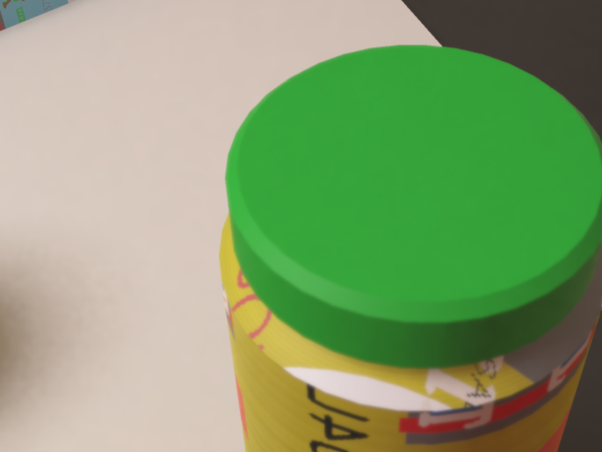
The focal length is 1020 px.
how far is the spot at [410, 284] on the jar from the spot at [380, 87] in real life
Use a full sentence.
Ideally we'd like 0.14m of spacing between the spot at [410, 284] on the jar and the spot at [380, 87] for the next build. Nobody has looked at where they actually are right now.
As the crow flies, the spot at [410, 284] on the jar to the spot at [380, 87] is 0.04m.

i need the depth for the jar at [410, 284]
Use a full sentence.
The z-distance from the camera to the jar at [410, 284] is 0.14m.

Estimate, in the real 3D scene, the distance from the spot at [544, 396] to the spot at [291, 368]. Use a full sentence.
A straight line from the spot at [544, 396] to the spot at [291, 368] would be 0.04m long.

